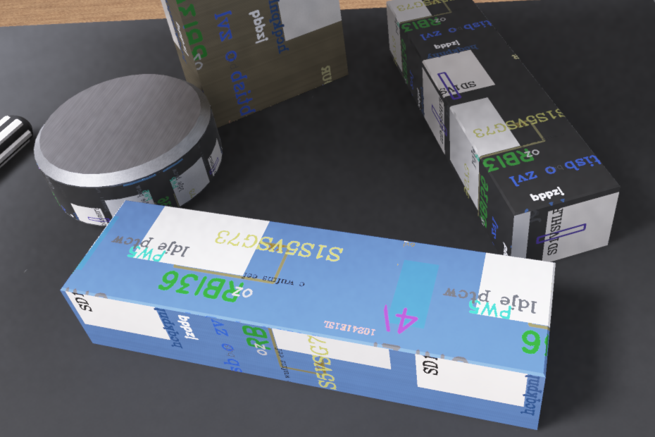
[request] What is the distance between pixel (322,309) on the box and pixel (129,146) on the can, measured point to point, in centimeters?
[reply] 13.9
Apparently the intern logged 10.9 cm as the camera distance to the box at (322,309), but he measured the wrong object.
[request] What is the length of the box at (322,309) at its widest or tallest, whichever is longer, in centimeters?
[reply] 18
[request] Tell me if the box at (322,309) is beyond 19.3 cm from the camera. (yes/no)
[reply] Yes.
